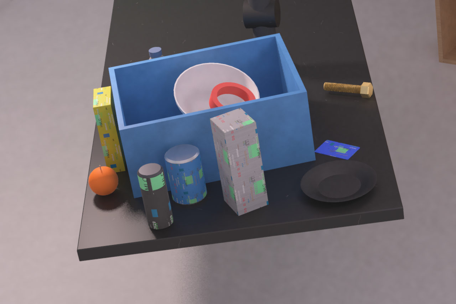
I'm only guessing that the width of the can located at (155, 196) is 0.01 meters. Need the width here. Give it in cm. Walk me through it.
Distance from the camera ≈ 252.7 cm
Endpoints: (143, 199), (167, 194)
Size in the image = √((167 − 143)² + (199 − 194)²) = 25 px
Focal length ≈ 1250 px
Physical size = distance from the camera × size in the image / focal length = 252.7 × 25 / 1250 = 5.1 cm
